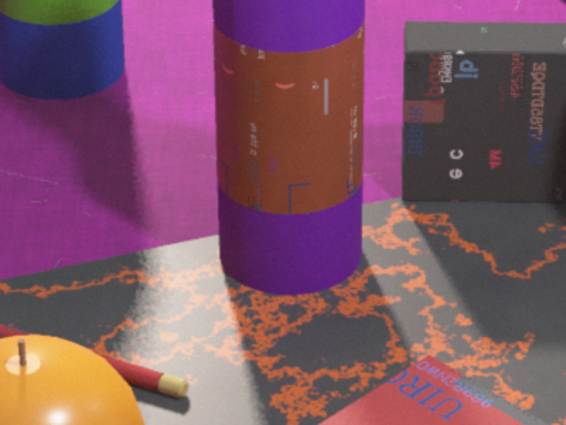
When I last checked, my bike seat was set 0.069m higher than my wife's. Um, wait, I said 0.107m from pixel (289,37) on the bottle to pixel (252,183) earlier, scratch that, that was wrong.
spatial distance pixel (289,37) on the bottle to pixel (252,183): 0.071m
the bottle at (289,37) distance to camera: 0.965m
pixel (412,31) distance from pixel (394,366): 0.153m
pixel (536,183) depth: 1.083m
